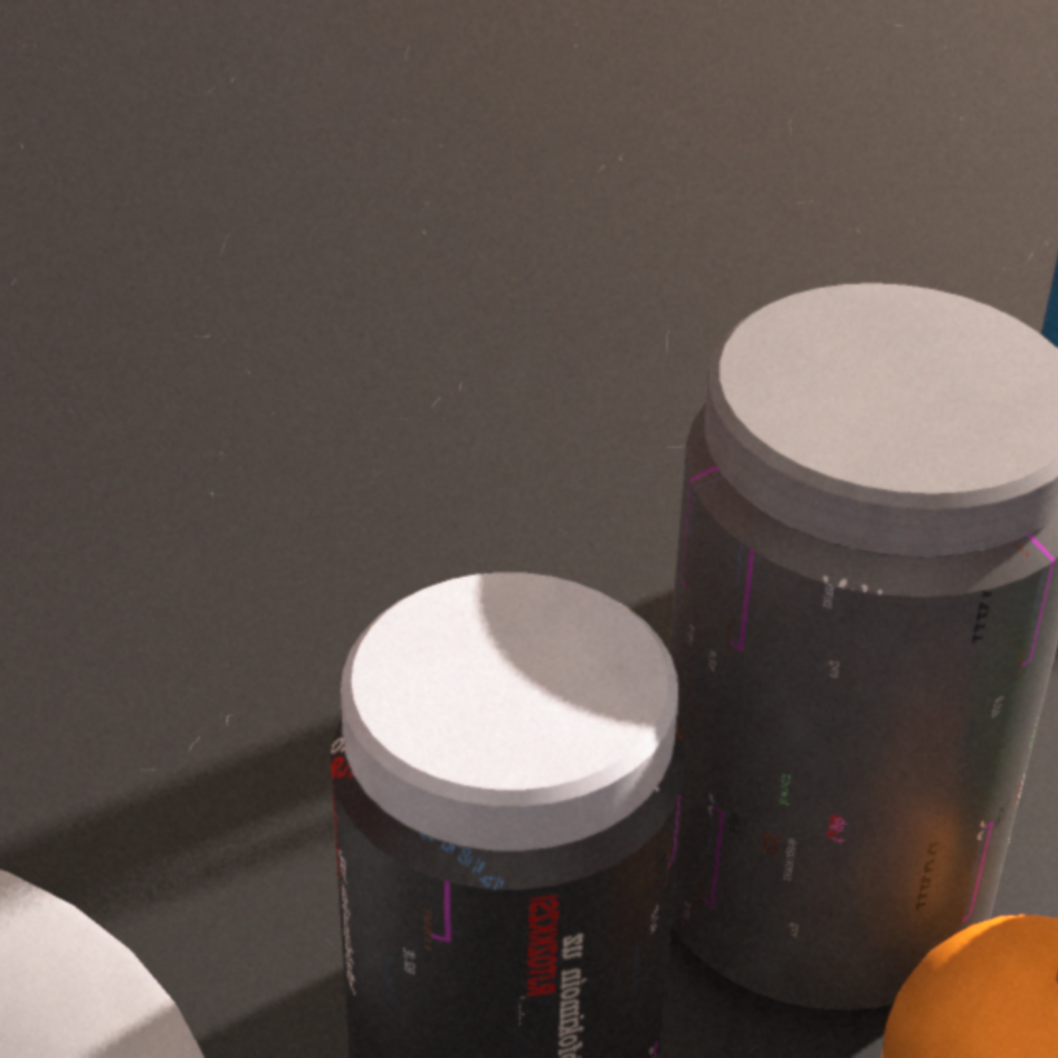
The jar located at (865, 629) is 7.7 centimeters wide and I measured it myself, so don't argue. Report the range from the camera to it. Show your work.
Actual size = 7.7 cm (from the question)
Edge pixels: (672, 630), (1052, 662)
Size in pixels = sqrt((1052 - 672)^2 + (662 - 630)^2) = 381 px
Focal length: about 2020 px
Distance from the camera = focal length * actual size / size in pixels = 2020 * 7.7 / 381 = 40.8 cm
